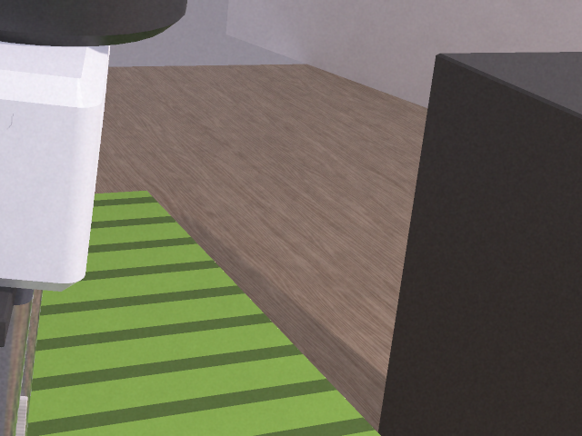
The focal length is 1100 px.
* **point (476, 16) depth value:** 166.1 inches
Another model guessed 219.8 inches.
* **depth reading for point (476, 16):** 166.1 inches
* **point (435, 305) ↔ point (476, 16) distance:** 109.7 inches
